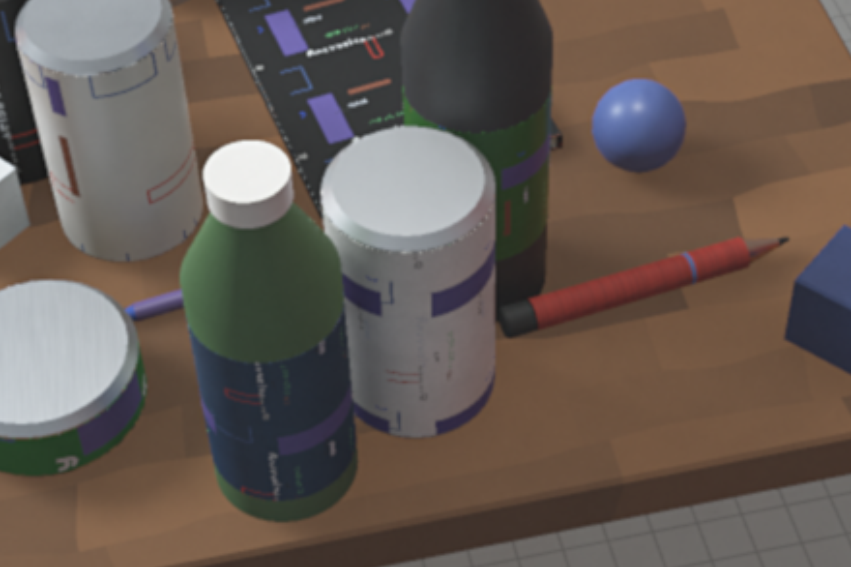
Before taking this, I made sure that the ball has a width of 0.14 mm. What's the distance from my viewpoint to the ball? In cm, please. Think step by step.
0.14 mm can't be right, so I'll go by the picture.
Real size ≈ 4.2 cm
Opposite edges: (592, 125), (685, 125)
Size in the image = 685 − 592 = 93 px
Focal length ≈ 1900 px
Depth = focal length × real size / size in the image = 1900 × 4.2 / 93 = 85.8 cm
